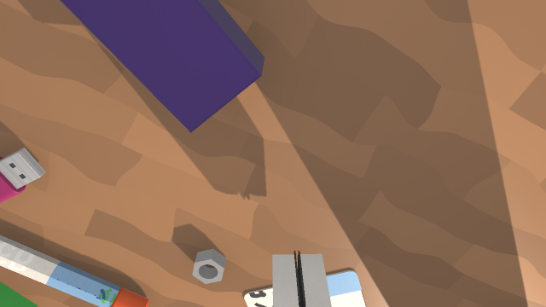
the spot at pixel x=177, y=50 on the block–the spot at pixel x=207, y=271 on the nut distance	104 mm.
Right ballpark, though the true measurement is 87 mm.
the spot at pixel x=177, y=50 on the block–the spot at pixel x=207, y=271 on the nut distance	87 mm.
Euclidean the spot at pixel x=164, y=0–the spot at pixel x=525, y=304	168 mm.
